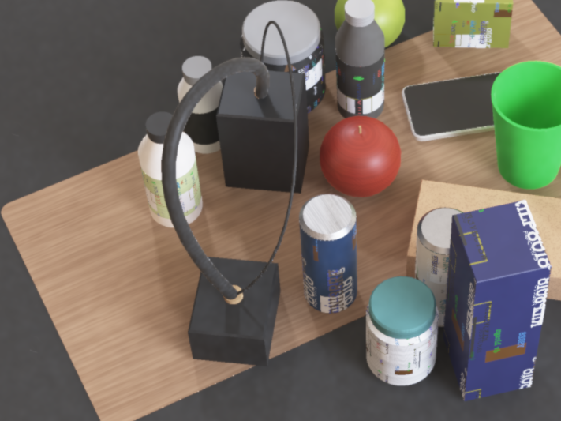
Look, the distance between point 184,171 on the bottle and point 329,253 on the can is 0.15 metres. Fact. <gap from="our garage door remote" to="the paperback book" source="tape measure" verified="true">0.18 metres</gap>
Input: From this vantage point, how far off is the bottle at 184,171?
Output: That's 1.19 metres.
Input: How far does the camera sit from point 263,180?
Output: 1.25 metres from the camera.
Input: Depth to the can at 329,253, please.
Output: The camera is 1.11 metres from the can at 329,253.
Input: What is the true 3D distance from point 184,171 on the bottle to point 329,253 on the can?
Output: It's 0.15 metres.
